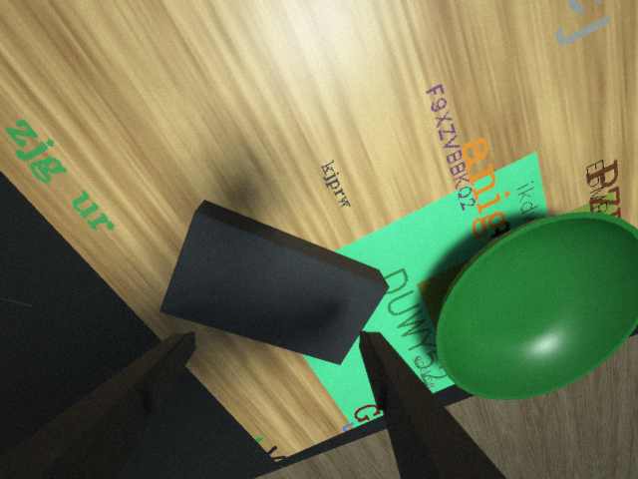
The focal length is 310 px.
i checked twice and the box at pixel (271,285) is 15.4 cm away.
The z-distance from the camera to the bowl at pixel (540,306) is 20 cm.
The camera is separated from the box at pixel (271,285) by 15.4 cm.
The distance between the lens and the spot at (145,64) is 13 cm.
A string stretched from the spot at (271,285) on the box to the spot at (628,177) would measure 20.5 cm.
